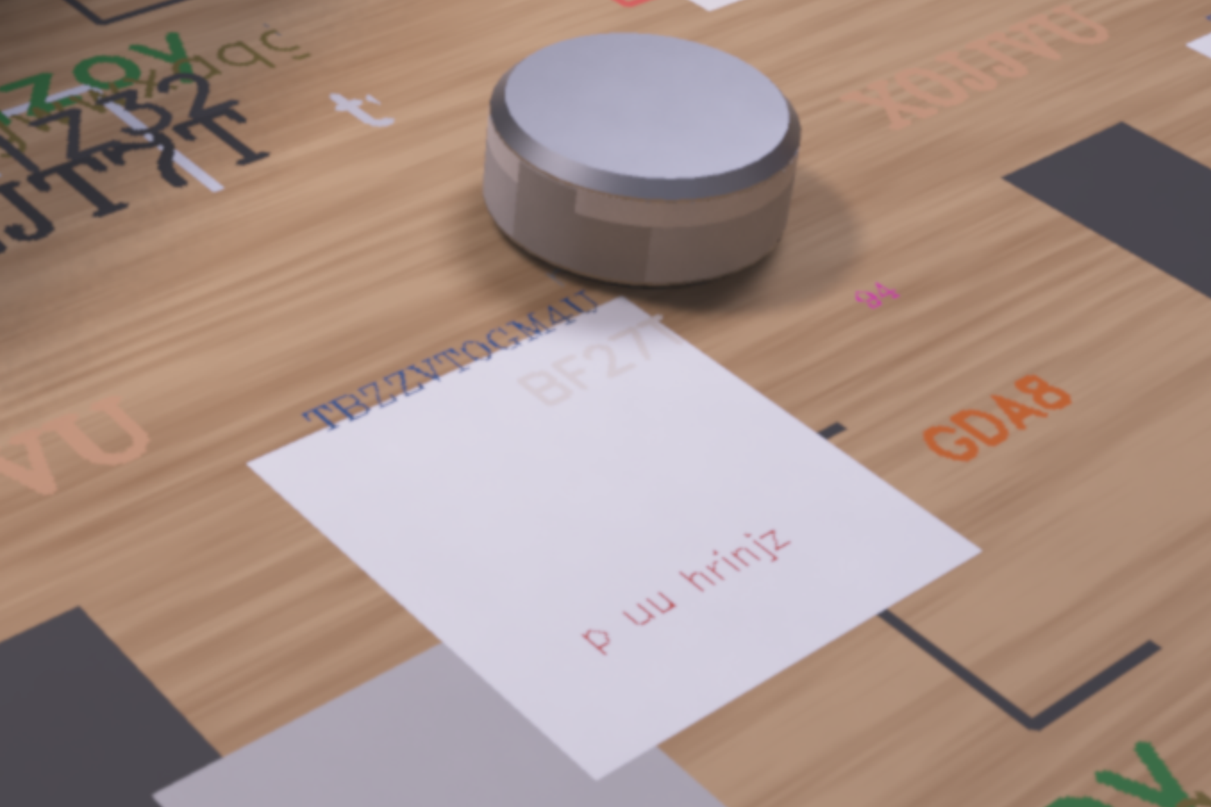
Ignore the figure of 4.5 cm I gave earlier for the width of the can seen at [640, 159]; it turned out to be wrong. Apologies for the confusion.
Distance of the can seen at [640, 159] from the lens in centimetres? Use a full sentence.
The depth of the can seen at [640, 159] is 59.9 centimeters.
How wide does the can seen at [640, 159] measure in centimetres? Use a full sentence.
For the can seen at [640, 159], the width is 8.2 centimeters.
